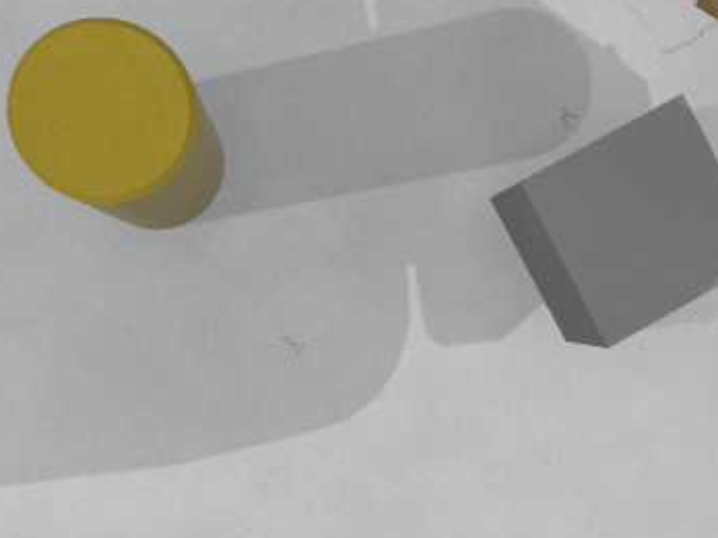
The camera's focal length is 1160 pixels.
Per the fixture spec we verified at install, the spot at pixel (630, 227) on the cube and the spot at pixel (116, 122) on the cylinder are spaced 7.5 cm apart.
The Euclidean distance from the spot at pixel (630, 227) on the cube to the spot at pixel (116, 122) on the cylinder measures 7.5 cm.
